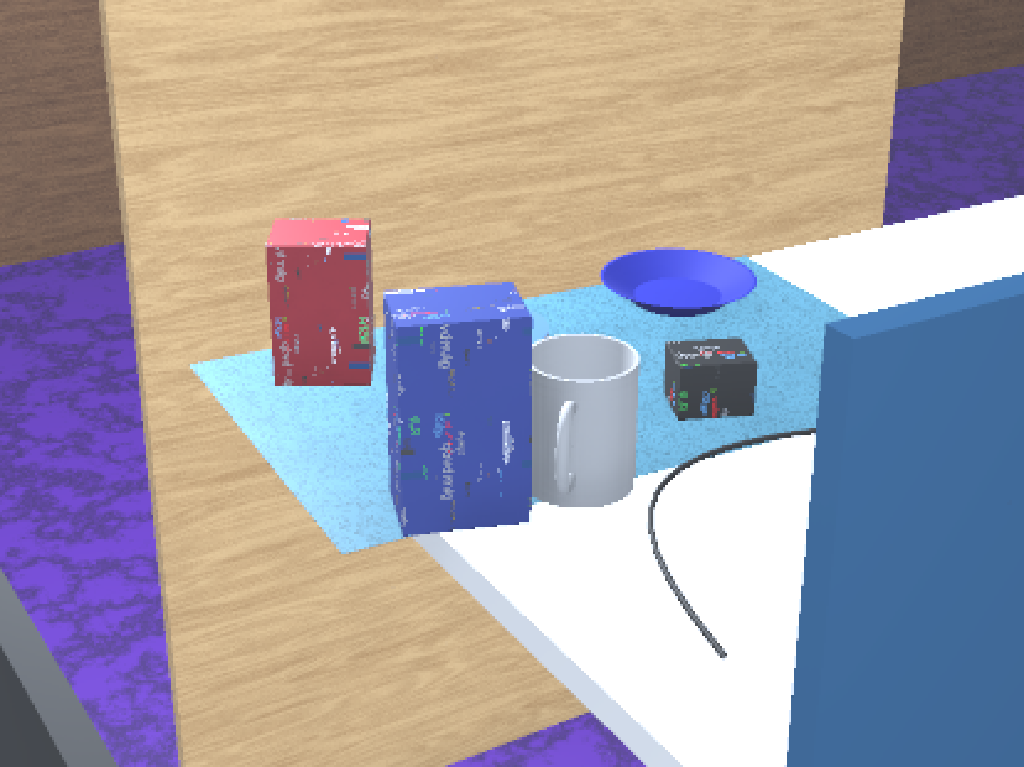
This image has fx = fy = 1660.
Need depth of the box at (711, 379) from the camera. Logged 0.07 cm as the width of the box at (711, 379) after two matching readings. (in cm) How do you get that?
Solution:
0.07 cm can't be right, so I'll go by the picture.
True span ≈ 7.4 cm
Endpoints: (665, 381), (754, 376)
Span in pixels = √((754 − 665)² + (381 − 376)²) = 89 px
Depth = focal length × true span / span in pixels = 1660 × 7.4 / 89 = 138.0 cm
